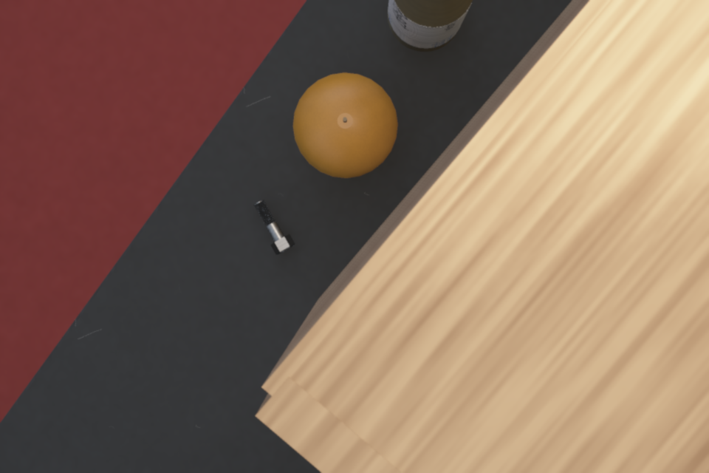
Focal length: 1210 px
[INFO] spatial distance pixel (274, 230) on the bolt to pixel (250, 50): 91.6 cm
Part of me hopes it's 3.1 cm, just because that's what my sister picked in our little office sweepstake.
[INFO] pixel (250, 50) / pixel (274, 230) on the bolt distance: 91.6 cm
